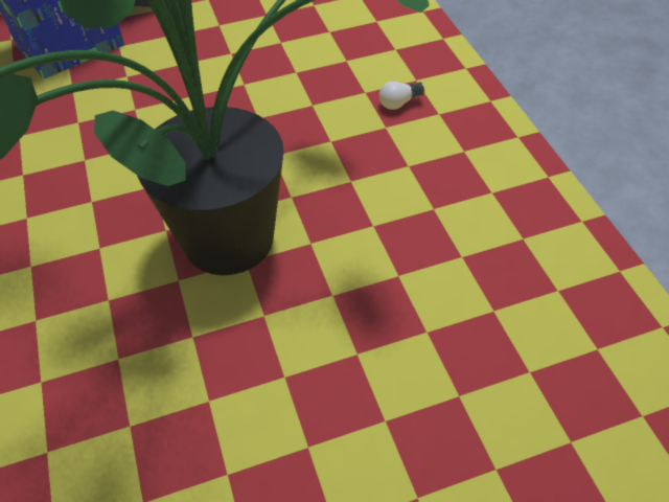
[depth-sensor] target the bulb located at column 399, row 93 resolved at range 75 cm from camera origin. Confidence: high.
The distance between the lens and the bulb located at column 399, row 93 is 75 cm.
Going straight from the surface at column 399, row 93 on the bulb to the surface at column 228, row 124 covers 23.3 cm.
